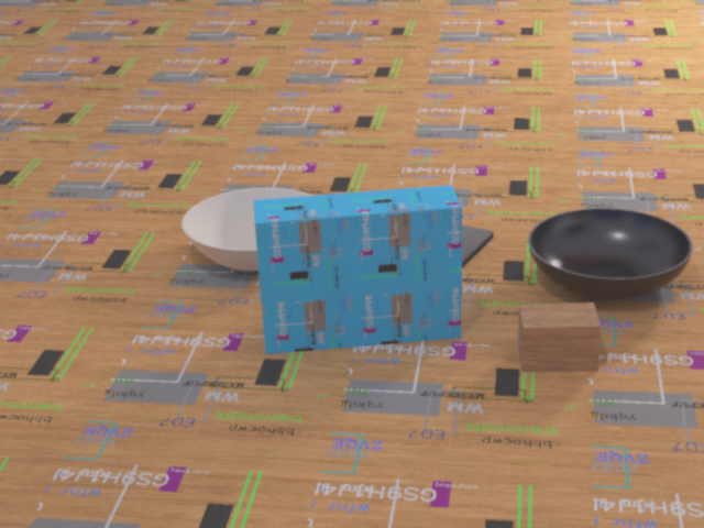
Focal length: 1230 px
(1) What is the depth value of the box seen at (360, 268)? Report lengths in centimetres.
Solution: Depth: 132.8 cm.
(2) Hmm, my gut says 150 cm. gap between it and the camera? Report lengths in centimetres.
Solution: The depth is 132.8 cm.
